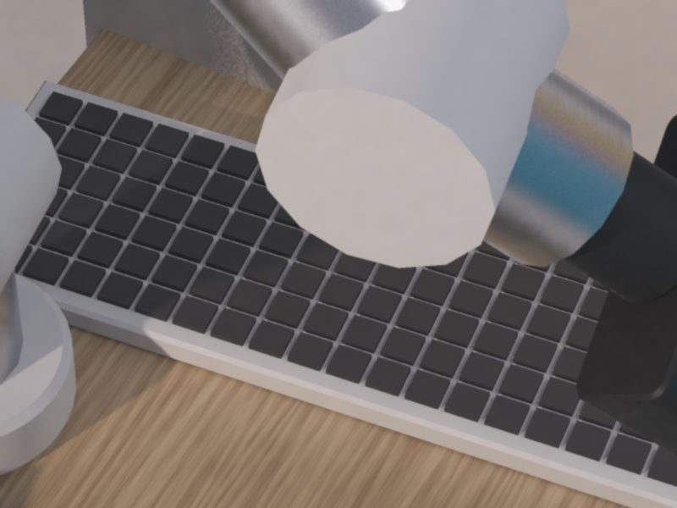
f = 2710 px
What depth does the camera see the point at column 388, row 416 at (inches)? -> approx. 47.7 in
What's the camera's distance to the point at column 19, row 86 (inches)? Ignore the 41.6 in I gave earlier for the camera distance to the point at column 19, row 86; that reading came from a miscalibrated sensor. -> approx. 104.4 in
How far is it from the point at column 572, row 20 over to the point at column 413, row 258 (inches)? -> approx. 14.5 in
